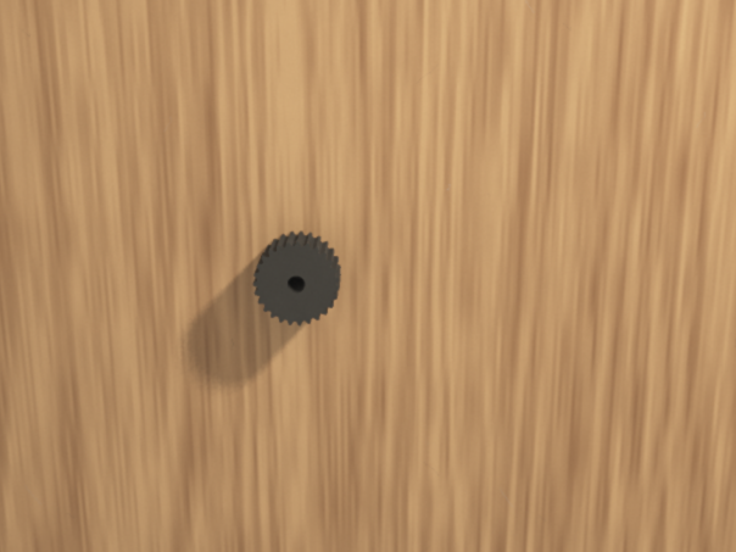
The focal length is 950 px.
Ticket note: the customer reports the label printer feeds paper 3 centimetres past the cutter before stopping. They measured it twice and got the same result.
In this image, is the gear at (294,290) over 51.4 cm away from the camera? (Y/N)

N.

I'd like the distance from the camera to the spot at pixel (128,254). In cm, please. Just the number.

33.6

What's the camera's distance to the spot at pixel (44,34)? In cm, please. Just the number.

31.6

